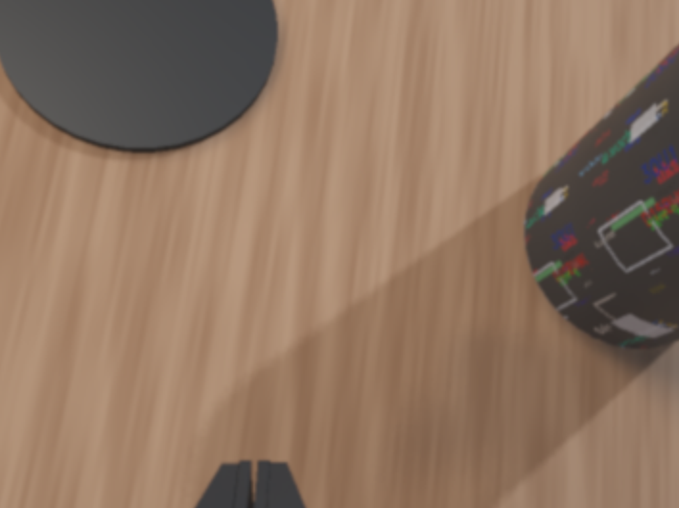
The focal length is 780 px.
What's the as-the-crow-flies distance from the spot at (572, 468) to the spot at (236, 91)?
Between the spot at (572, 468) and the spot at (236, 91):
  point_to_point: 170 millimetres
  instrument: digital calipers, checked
170 millimetres
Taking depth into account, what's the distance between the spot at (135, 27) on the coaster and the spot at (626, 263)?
178 millimetres
